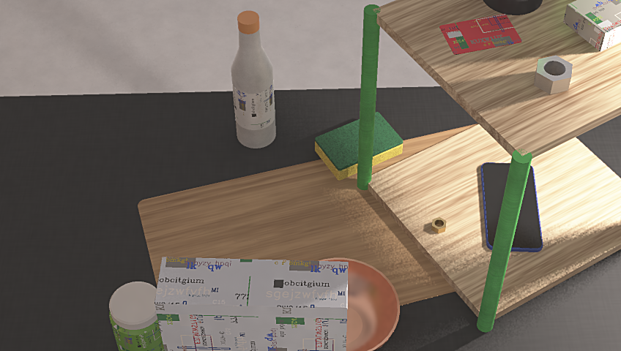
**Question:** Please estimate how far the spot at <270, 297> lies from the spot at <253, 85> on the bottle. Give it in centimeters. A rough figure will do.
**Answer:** approximately 49 cm

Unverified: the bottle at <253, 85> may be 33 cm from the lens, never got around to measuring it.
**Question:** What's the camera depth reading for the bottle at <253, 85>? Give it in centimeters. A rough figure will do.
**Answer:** approximately 144 cm

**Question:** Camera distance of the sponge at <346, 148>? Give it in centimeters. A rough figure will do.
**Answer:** approximately 149 cm

